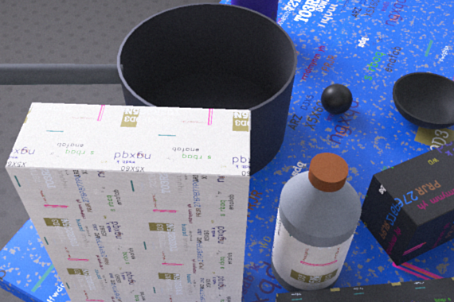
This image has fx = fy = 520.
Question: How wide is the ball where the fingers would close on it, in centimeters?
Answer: Something like 3.8 cm.

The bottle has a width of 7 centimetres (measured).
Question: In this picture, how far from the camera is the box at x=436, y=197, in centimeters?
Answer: 51.8 cm from the camera.

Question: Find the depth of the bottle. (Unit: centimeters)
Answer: Depth: 44.5 cm.

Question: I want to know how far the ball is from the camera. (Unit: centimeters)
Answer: 68.1 cm from the camera.

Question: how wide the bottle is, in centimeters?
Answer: 7 cm

